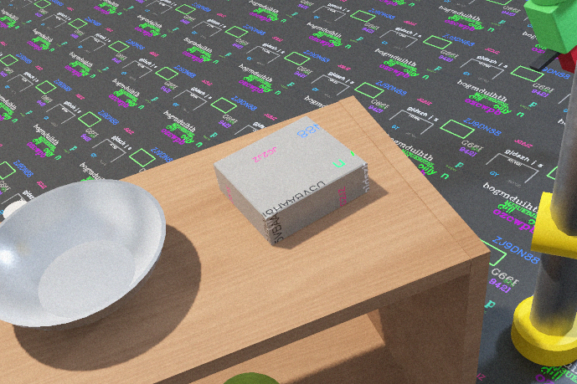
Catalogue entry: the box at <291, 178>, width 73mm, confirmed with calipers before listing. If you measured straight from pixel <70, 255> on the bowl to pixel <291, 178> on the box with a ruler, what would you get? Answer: about 139mm
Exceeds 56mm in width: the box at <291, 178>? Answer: yes
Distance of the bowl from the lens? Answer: about 398mm
